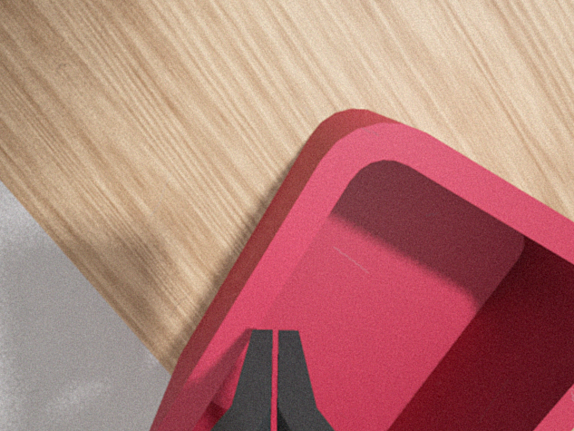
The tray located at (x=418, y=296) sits 15 centimeters from the camera.
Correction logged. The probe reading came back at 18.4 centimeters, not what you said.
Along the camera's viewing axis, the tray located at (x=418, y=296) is 18.4 centimeters out.
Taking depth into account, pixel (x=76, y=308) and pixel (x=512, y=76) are 17.8 centimeters apart.
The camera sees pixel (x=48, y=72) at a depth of 16.8 centimeters.
